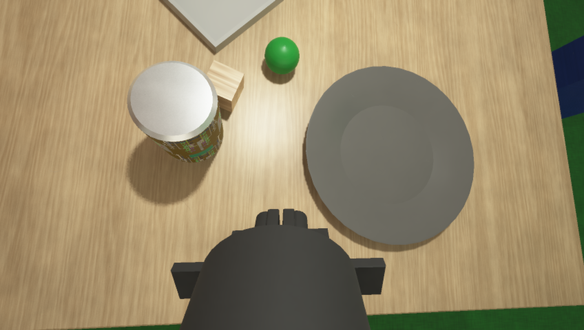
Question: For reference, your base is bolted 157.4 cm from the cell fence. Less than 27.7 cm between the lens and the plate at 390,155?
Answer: Nope

